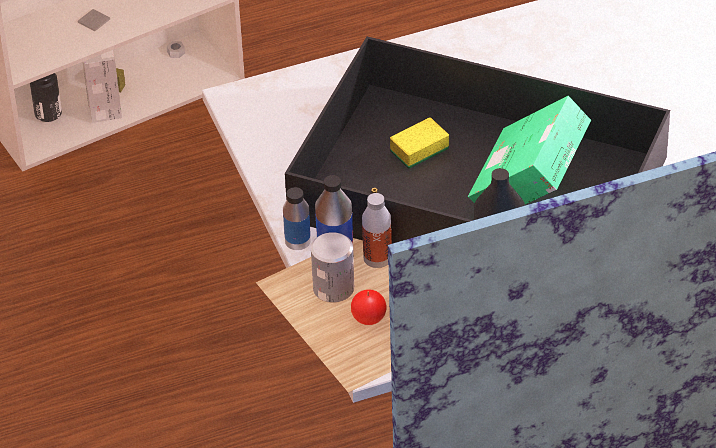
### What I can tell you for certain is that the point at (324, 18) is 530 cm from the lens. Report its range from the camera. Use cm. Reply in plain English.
The depth is 530 cm.

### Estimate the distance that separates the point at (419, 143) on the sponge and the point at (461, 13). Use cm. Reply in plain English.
136 cm

